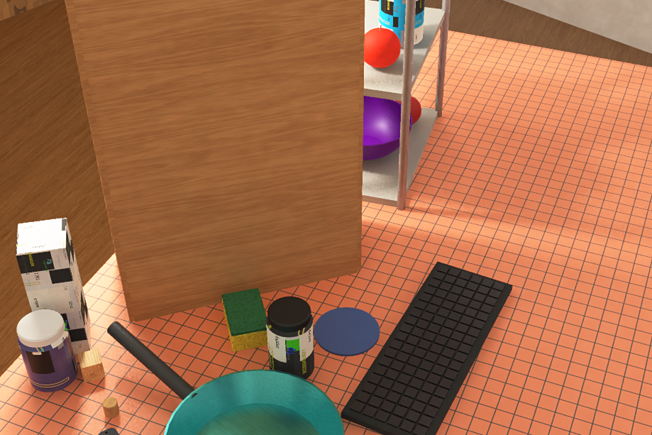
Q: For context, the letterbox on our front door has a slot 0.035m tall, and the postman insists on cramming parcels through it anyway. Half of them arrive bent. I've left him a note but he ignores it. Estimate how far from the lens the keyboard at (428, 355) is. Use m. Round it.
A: 1.4m
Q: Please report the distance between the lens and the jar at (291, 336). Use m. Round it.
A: 1.3m
